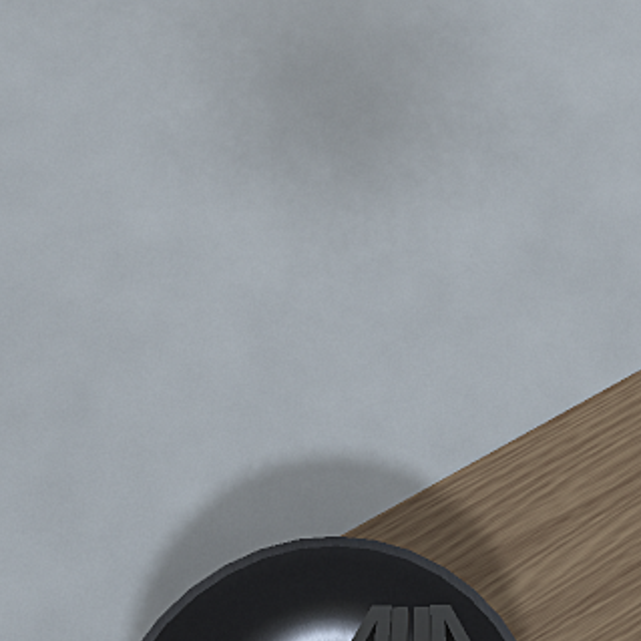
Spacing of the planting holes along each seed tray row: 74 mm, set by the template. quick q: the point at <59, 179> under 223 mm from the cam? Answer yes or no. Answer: No
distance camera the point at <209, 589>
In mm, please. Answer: Approximately 230 mm
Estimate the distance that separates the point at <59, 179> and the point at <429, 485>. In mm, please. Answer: Approximately 191 mm
